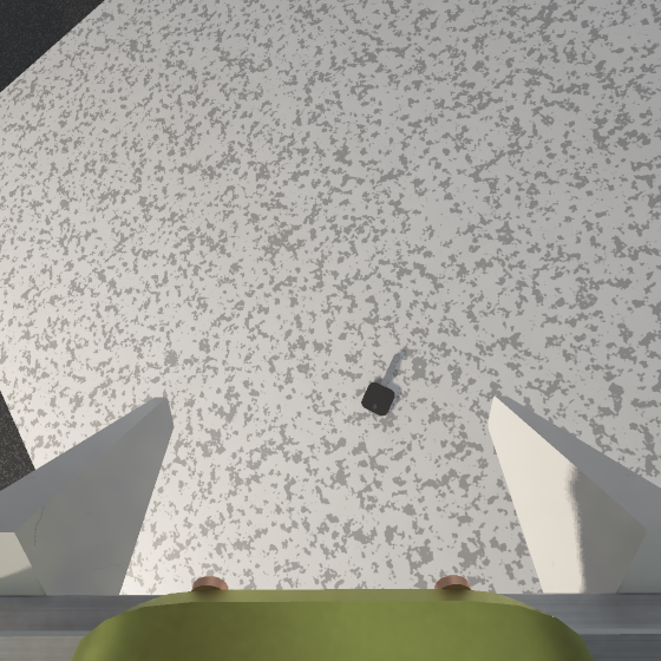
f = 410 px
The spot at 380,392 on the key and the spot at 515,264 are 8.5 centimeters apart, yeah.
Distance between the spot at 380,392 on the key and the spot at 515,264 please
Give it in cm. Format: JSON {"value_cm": 8.5}
